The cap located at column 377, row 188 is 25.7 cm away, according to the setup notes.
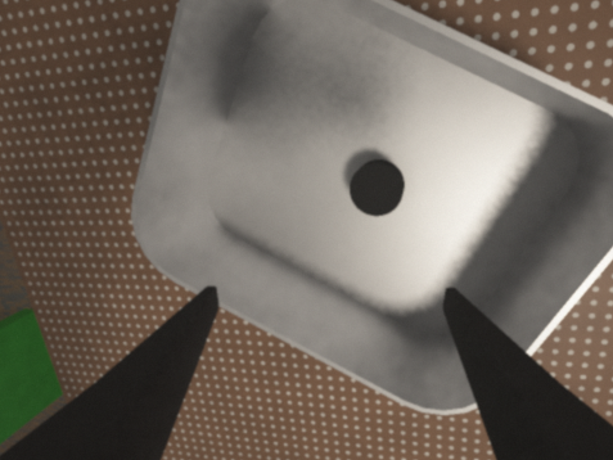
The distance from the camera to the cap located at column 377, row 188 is 25.7 cm.
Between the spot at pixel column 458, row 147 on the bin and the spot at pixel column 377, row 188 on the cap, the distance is 6.3 cm.
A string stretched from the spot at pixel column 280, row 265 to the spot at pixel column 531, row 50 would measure 23.4 cm.
